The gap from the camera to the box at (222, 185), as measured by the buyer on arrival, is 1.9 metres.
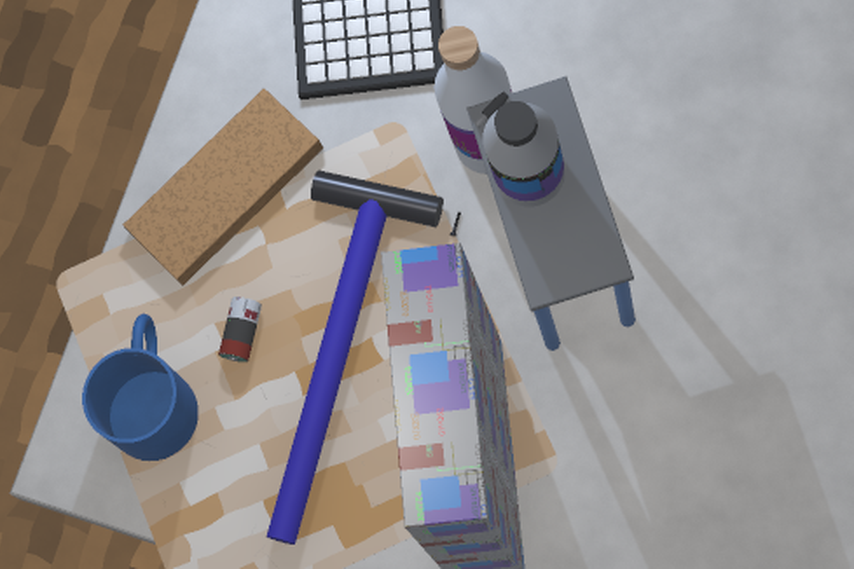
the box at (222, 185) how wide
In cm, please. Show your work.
Distance from the camera = 190.0 cm (as stated)
Edge pixels: (194, 155), (252, 215)
Size in the image = sqrt((252 - 194)**2 + (215 - 155)**2) = 83 px
Focal length ~ 2240 px
Real size = distance from the camera * size in the image / focal length = 190.0 * 83 / 2240 = 7.0 cm
